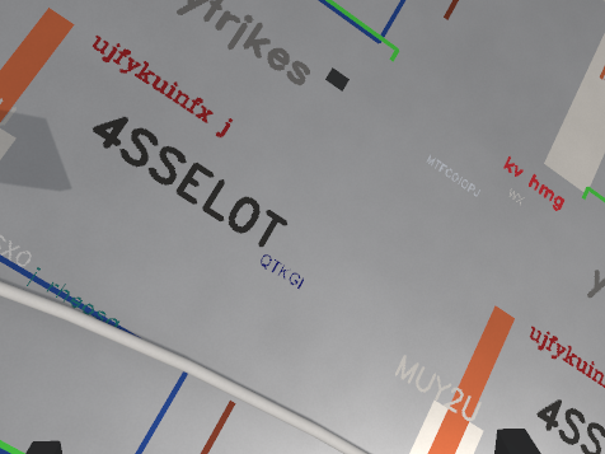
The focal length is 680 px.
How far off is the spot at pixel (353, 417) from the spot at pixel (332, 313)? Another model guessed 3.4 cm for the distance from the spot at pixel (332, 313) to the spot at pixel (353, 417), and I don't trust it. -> Straight line: 3.9 cm.
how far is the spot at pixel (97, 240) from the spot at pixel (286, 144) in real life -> Close to 8.1 cm.
